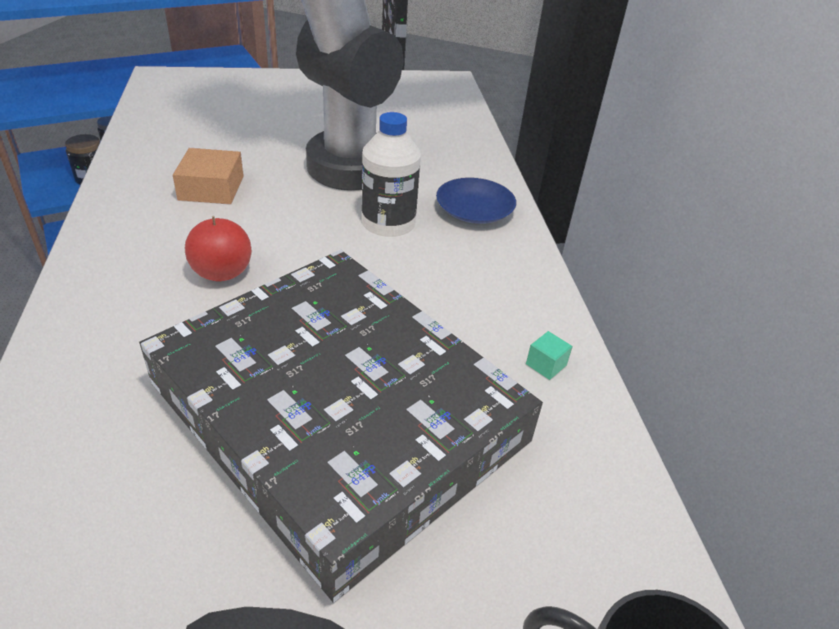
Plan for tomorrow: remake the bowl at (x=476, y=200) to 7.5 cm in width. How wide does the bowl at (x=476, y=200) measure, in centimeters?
~9.7 cm.

